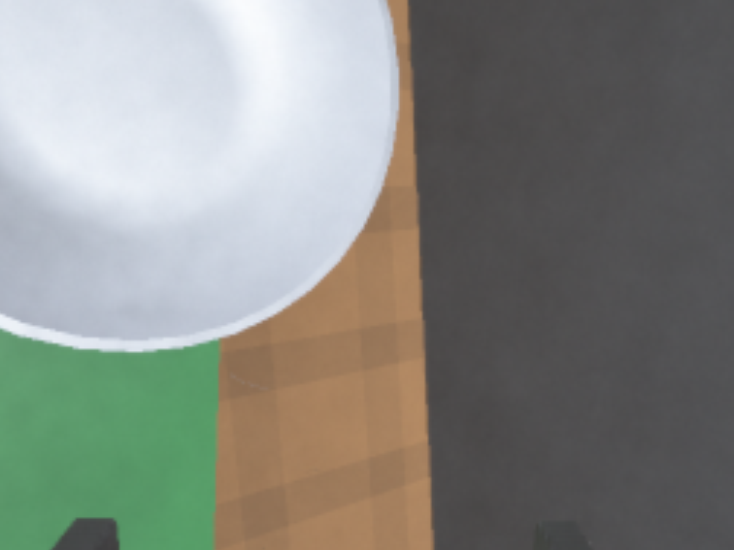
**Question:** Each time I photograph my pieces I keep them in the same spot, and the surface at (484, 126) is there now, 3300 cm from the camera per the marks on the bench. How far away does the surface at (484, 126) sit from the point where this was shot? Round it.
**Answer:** It looks closer to 66 cm, so I'd double-check that 3300 cm.

